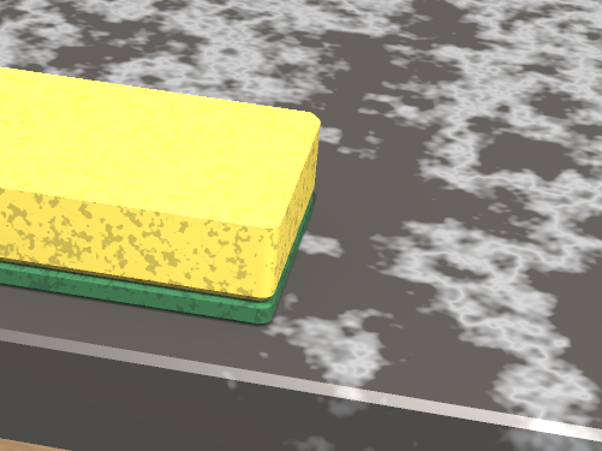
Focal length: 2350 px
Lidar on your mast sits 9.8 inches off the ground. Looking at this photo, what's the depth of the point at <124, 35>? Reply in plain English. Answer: The range from the camera to the point at <124, 35> is 28 inches.
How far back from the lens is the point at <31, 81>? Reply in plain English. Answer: The z-distance from the camera to the point at <31, 81> is 23.9 inches.
